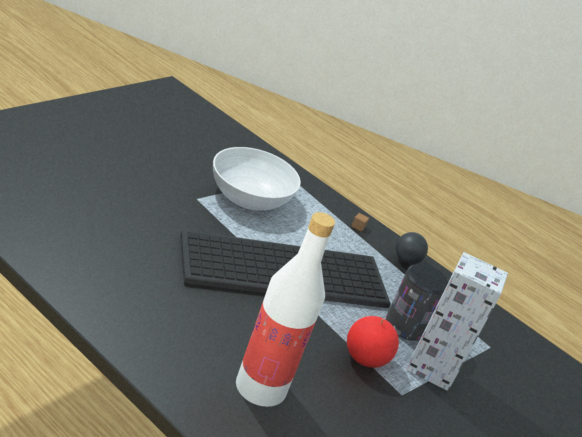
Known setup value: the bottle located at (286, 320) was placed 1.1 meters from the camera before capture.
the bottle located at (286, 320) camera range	1.1 meters.
